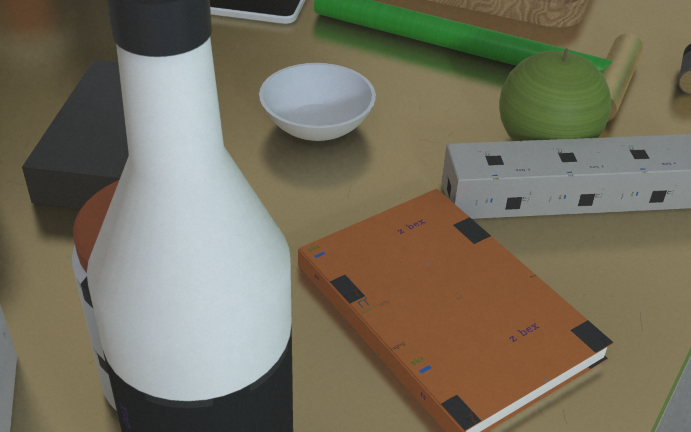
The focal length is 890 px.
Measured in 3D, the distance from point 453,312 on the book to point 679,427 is 1.147 m.
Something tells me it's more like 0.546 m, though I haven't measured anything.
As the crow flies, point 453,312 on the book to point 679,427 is 1.147 m.
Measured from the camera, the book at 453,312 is 0.551 m away.
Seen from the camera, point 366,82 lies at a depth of 0.718 m.
